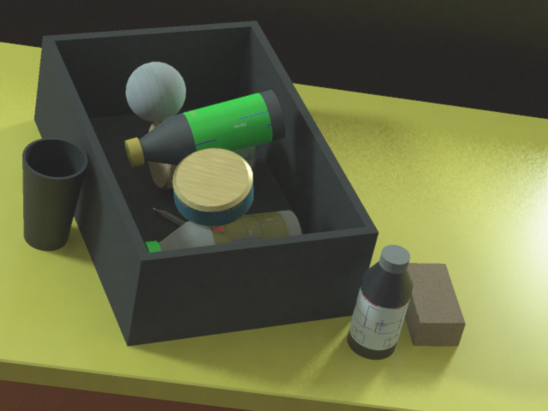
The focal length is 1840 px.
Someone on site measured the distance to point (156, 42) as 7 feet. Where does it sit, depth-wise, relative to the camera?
7 feet
